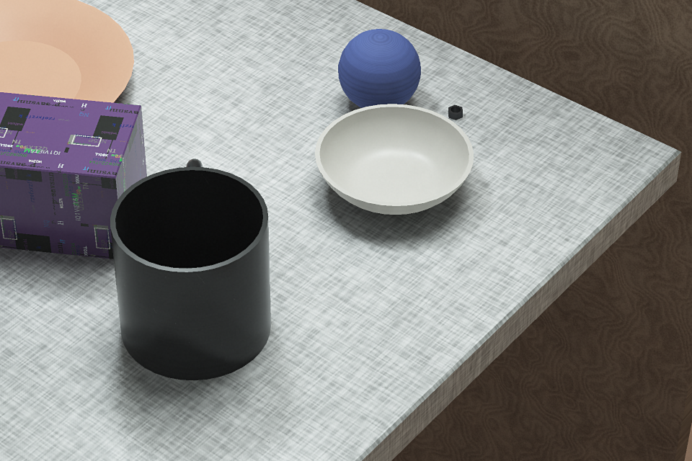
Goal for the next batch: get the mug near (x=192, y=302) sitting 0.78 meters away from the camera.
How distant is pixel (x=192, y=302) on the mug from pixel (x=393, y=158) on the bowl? The straight-line distance between pixel (x=393, y=158) on the bowl and pixel (x=192, y=302) on the mug is 0.241 meters.
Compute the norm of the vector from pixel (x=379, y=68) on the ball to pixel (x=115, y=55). Going straight from pixel (x=379, y=68) on the ball to pixel (x=115, y=55) covers 0.193 meters.
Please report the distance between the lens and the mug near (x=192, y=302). Along the camera's viewing axis, the mug near (x=192, y=302) is 1.086 meters out.
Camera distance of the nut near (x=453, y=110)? The camera sees the nut near (x=453, y=110) at a depth of 1.318 meters.
